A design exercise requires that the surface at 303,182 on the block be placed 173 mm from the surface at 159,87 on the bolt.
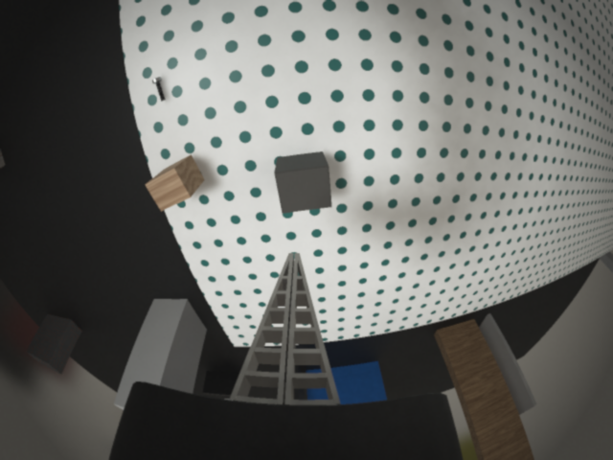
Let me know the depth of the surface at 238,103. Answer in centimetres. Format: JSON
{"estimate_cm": 23.4}
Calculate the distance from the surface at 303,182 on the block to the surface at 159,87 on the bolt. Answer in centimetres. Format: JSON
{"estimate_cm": 20}
